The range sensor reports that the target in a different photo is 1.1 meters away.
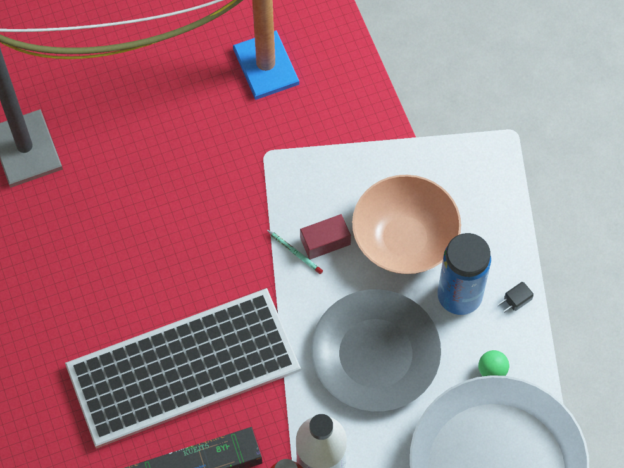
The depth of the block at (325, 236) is 2.4 meters.
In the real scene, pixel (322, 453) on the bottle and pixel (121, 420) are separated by 0.32 meters, point to point.
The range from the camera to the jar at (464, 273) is 2.26 meters.
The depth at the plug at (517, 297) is 2.38 meters.
